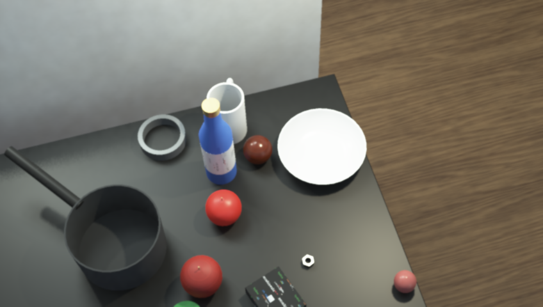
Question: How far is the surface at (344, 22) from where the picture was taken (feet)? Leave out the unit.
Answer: 8.2

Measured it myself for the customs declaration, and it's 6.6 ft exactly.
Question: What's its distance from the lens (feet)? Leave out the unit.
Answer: 6.6

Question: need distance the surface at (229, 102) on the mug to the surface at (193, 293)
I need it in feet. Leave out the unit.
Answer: 1.1

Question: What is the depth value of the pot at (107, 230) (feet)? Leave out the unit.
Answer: 3.9

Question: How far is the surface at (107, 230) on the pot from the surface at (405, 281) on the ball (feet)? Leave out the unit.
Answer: 1.5

